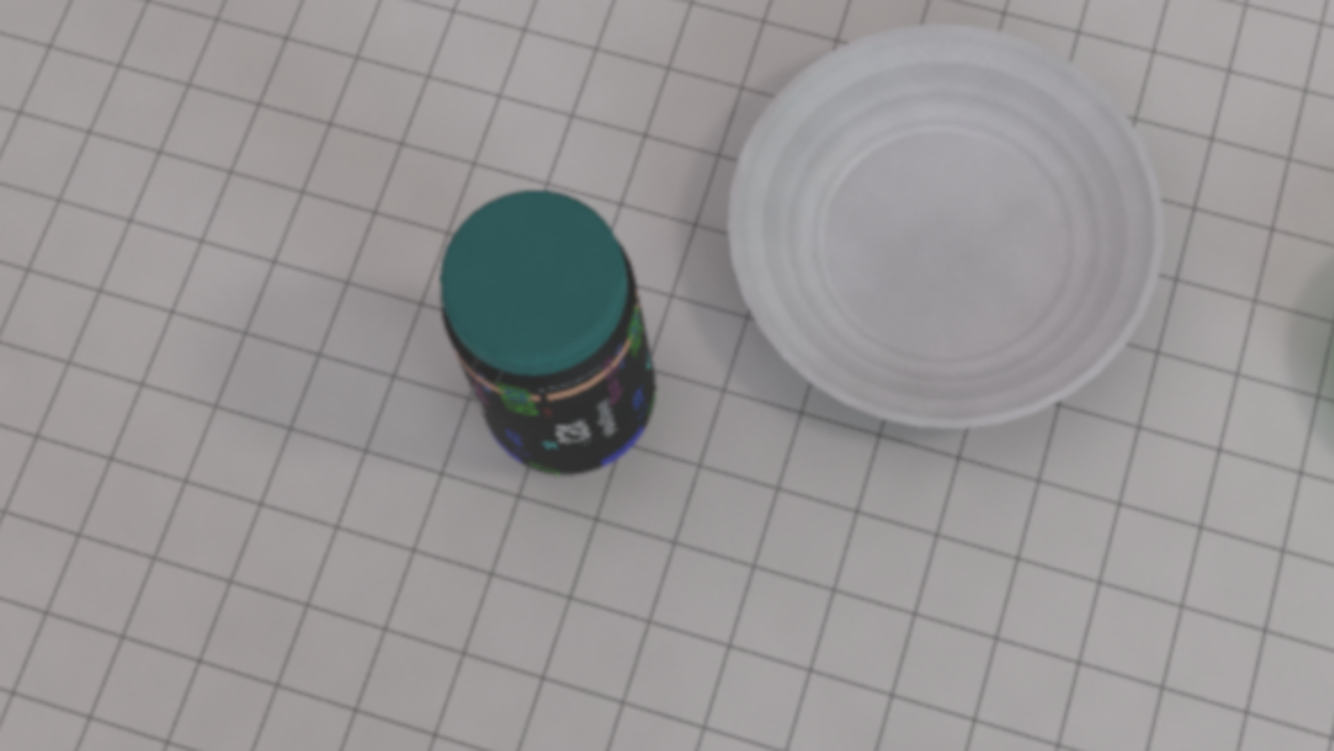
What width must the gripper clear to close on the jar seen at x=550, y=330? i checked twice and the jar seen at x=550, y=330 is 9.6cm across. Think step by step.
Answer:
Physical span: about 9.6 cm (your figure)
No estimate is needed, so the answer is 9.6 cm.
